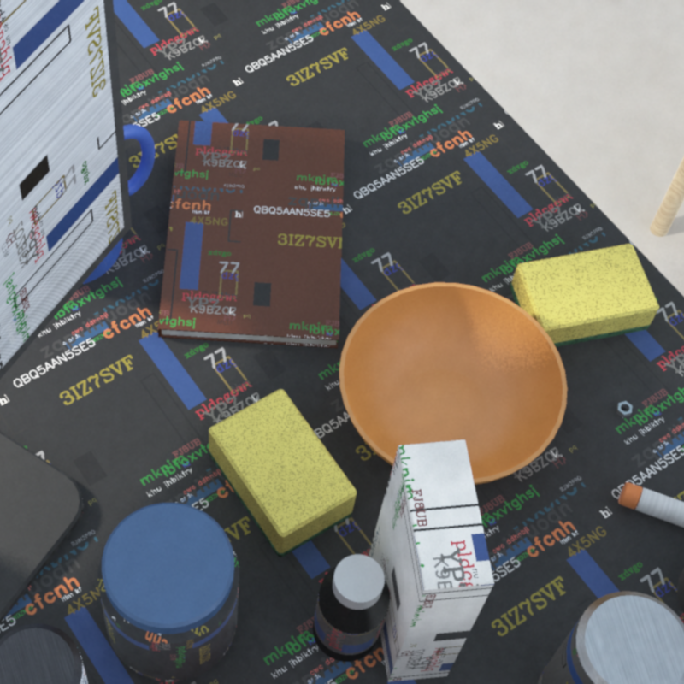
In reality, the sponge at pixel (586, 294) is 6.4 cm wide.
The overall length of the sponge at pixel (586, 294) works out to 9.4 cm.
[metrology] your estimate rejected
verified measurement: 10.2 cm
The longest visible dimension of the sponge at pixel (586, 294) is 10.2 cm.
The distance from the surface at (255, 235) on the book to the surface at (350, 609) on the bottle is 35.4 cm.
